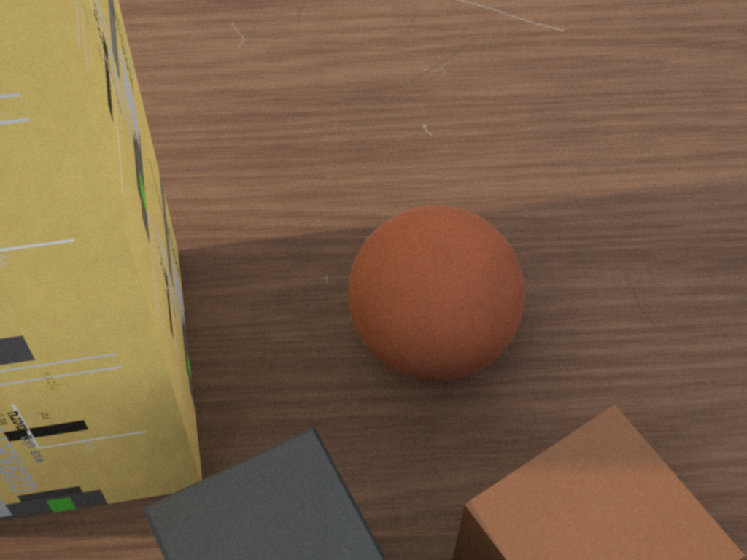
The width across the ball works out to 4.1 cm.
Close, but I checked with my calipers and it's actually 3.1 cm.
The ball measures 3.1 cm across.
